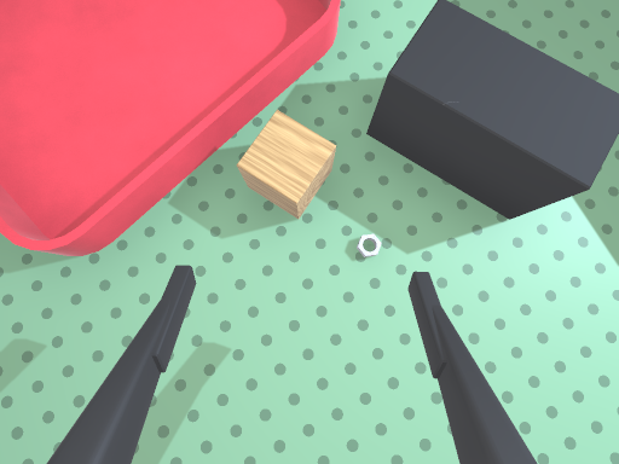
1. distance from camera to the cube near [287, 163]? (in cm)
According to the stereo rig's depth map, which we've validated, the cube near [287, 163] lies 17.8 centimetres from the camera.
17.8
